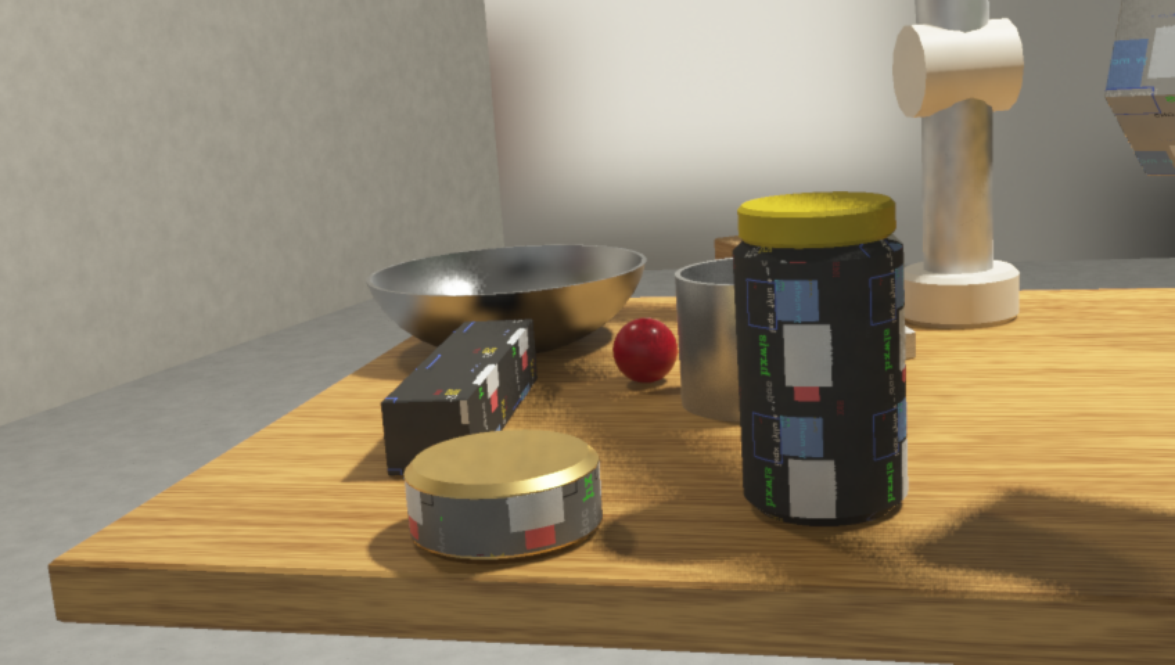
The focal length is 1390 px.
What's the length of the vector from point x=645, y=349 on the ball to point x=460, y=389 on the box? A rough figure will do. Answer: around 16 cm
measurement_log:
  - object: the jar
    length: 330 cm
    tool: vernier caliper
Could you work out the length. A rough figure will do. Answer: I think there's been a mix-up: it looks like 14 cm, not 330 cm.
